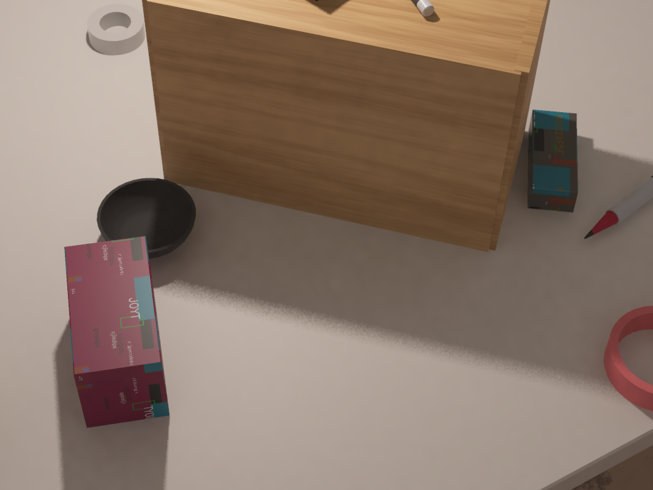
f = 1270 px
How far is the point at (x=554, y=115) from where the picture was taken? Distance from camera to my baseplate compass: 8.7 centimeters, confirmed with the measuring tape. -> 120.9 centimeters
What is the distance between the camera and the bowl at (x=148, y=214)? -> 115.5 centimeters
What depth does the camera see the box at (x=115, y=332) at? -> 98.3 centimeters
